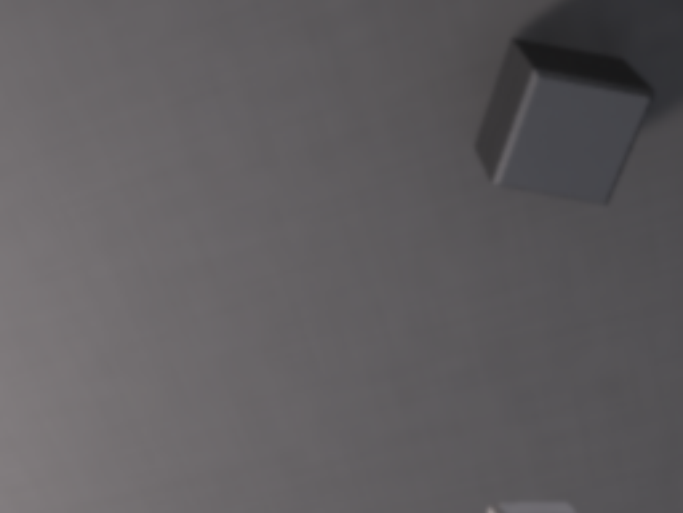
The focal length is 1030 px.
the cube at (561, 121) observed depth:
271 millimeters
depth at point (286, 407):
340 millimeters
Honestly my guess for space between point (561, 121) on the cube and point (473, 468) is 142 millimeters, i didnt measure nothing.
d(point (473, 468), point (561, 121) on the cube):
135 millimeters
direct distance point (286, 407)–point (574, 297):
95 millimeters
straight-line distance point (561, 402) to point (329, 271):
89 millimeters
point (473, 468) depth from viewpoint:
356 millimeters
